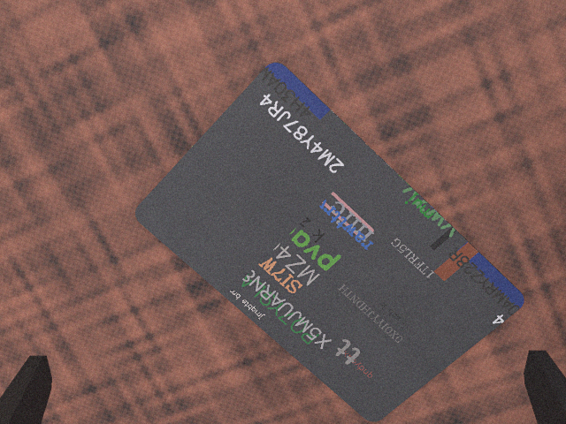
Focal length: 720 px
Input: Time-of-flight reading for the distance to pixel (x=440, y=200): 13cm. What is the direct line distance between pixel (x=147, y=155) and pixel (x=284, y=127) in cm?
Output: roughly 2.6 centimeters
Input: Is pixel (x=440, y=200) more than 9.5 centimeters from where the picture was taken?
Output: yes
